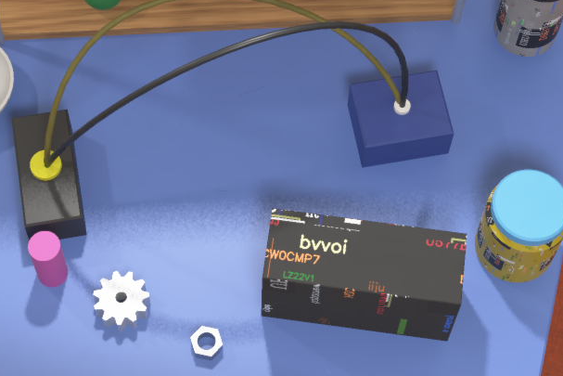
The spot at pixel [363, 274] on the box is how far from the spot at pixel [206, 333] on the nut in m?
0.17
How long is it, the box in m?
0.17
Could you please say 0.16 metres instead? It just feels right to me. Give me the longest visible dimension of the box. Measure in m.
0.17
